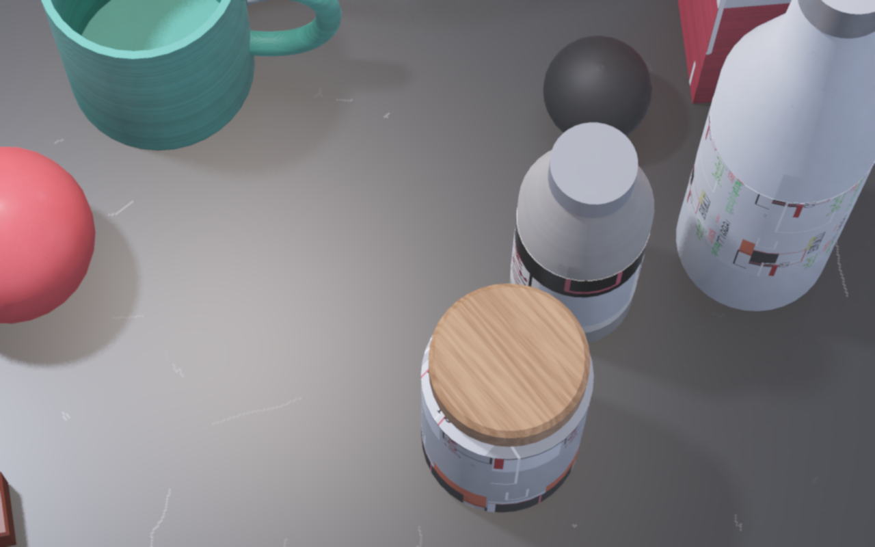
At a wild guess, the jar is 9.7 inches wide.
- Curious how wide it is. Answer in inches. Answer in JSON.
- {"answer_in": 2.3}
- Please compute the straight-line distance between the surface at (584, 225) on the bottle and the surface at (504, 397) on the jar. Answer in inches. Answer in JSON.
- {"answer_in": 2.6}
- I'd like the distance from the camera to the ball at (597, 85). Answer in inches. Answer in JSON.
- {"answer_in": 35.1}
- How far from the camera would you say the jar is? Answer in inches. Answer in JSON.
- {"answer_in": 31}
